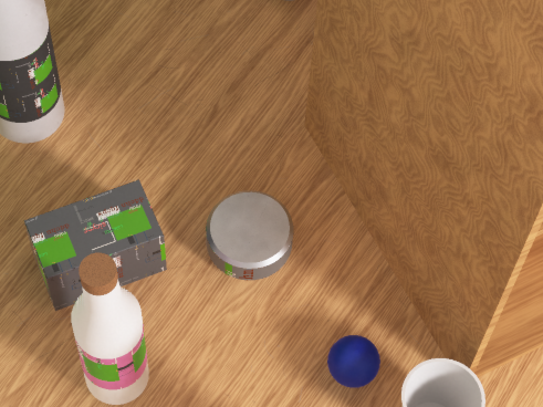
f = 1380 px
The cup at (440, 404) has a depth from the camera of 4.2 ft.
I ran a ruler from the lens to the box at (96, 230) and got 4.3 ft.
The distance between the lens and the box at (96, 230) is 4.3 ft.
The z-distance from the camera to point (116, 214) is 4.3 ft.
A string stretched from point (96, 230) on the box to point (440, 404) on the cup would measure 1.2 ft.
